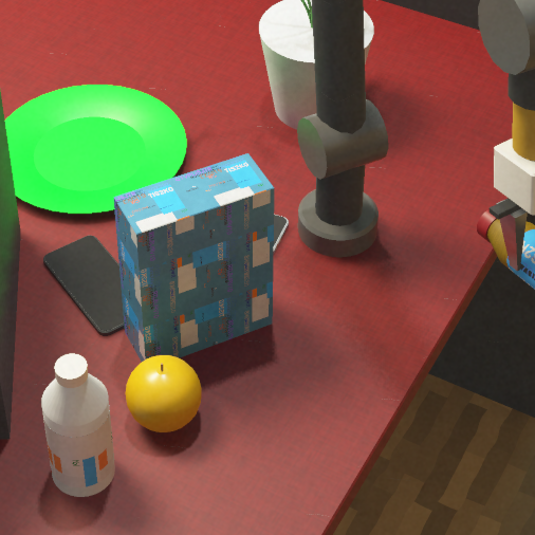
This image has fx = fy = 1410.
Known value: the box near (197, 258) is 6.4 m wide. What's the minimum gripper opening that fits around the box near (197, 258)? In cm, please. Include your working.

6.4 m can't be right, so I'll go by the picture.
Depth ≈ 144.8 cm
Edge pixels: (120, 263), (272, 250)
Span in pixels = √((272 − 120)² + (263 − 250)²) = 153 px
Physical span = depth × span in pixels ÷ focal length = 144.8 × 153 ÷ 1410 = 15.7 cm
